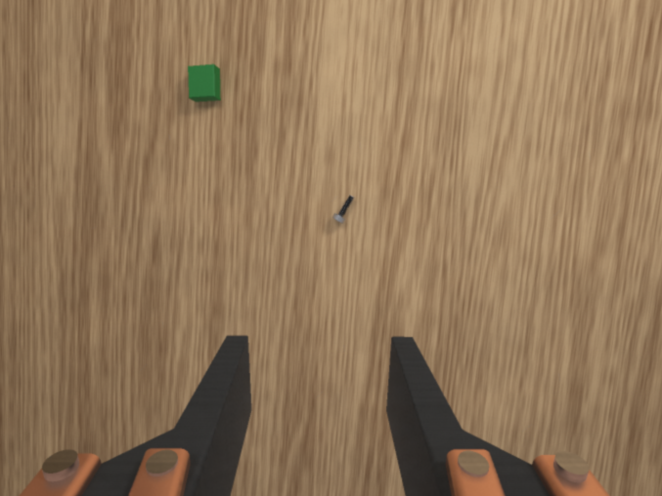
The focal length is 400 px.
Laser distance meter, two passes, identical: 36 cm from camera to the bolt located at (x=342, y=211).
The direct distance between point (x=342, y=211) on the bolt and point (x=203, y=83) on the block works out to 17.2 cm.
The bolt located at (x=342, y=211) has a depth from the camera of 36 cm.
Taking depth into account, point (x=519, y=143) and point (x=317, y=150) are 17.2 cm apart.
